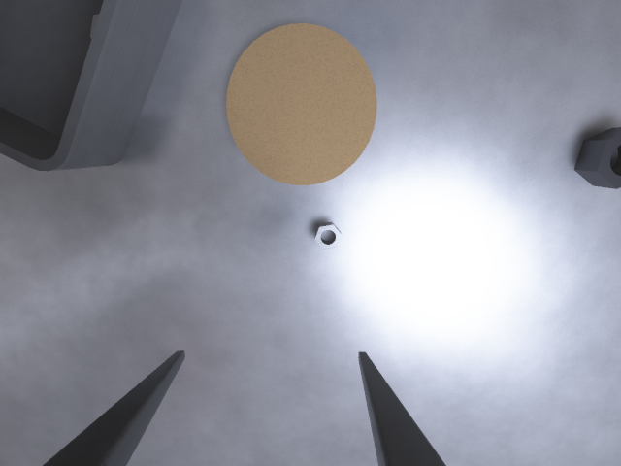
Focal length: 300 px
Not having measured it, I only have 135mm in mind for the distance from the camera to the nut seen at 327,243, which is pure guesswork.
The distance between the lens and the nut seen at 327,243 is 209mm.
